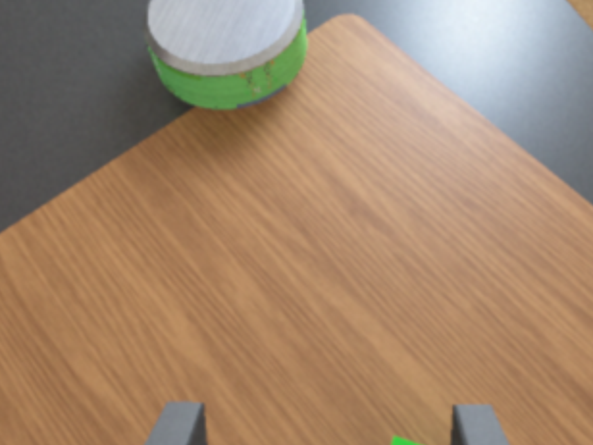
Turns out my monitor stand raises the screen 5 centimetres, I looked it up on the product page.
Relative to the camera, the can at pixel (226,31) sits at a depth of 35.6 centimetres.
